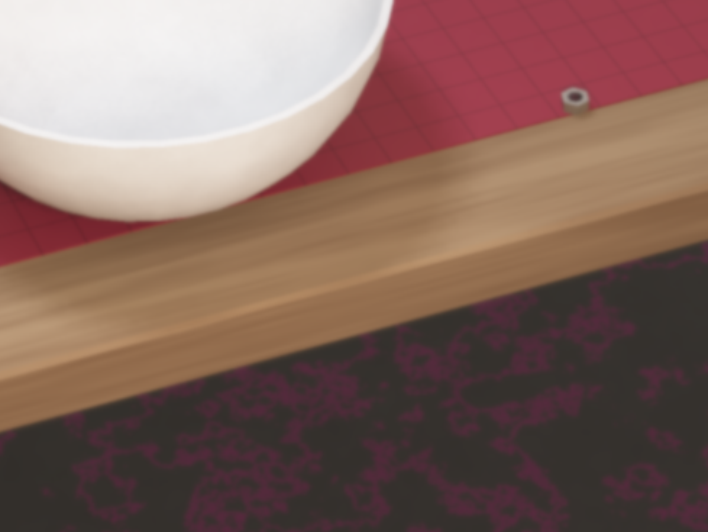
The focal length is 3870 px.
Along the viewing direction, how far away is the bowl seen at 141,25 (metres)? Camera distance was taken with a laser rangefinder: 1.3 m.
1.3 m
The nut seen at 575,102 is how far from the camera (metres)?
1.28 m
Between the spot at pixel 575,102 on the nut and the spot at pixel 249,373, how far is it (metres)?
0.93 m
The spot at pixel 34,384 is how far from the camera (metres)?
1.19 m
